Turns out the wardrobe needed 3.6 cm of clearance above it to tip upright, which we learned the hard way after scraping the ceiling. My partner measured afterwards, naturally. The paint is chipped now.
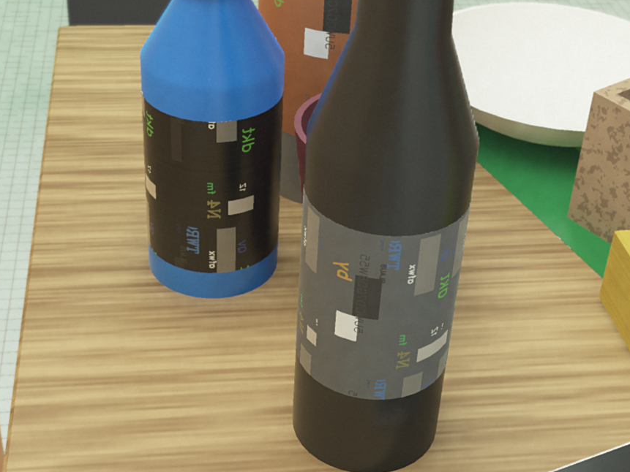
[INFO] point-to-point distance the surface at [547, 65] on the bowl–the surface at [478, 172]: 13.8 cm
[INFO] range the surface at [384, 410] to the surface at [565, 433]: 9.1 cm
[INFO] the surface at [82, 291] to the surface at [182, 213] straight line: 6.6 cm
